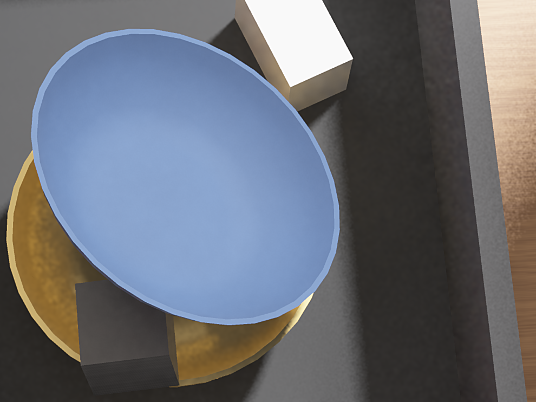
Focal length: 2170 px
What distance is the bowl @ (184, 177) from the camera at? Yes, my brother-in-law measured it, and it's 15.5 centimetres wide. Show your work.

Real size: about 15.5 cm (from the question)
Endpoints: (53, 66), (316, 288)
Size in pixels = sqrt((316 - 53)^2 + (288 - 66)^2) = 344 px
Depth = focal length * real size / size in pixels = 2170 * 15.5 / 344 = 97.8 cm
